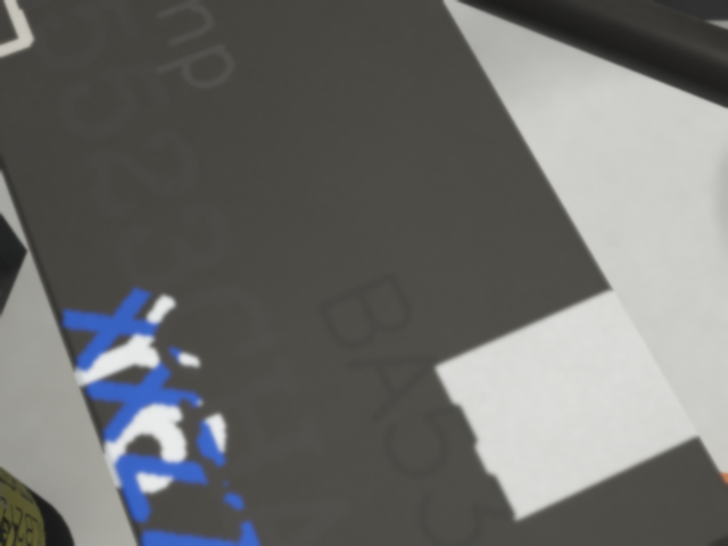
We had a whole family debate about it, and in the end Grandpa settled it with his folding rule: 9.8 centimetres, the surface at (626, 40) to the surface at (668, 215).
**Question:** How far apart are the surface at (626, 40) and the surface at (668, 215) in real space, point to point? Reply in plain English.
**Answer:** Straight-line distance, the surface at (626, 40) to the surface at (668, 215): 9.8 centimetres.

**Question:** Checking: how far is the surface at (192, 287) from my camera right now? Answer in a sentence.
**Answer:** The depth at the surface at (192, 287) is 10 centimetres.

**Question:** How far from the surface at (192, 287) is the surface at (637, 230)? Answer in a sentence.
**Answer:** The Euclidean distance from the surface at (637, 230) to the surface at (192, 287) measures 28.6 centimetres.

